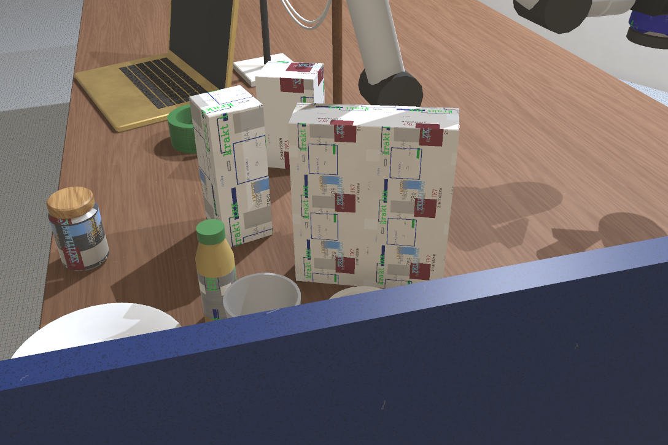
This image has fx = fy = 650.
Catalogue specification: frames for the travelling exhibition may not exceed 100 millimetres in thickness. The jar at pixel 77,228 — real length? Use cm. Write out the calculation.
Distance ≈ 82.8 cm
Endpoints: (66, 187), (88, 269)
Size in pixels = √((88 − 66)² + (269 − 187)²) = 85 px
Physical size = distance × size in pixels / focal length = 82.8 × 85 / 650 = 10.8 cm
